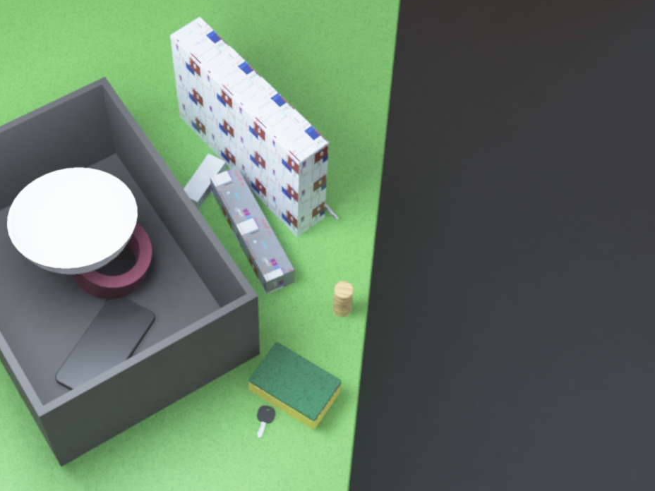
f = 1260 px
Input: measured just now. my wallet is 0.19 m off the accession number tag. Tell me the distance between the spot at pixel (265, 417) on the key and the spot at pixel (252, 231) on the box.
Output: 0.27 m
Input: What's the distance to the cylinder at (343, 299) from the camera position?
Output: 1.69 m
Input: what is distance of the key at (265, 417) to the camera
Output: 1.66 m
